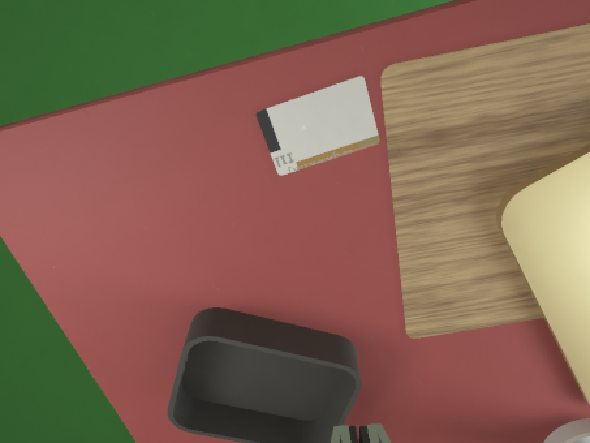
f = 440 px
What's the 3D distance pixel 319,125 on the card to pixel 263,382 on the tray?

27.6 centimeters.

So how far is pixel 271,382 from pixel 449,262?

22.3 centimeters.

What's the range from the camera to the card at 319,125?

34.6 centimeters.

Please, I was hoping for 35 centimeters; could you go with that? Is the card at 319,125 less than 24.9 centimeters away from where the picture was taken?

No.

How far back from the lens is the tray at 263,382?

46 centimeters.

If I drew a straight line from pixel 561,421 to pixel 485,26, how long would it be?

44.8 centimeters.

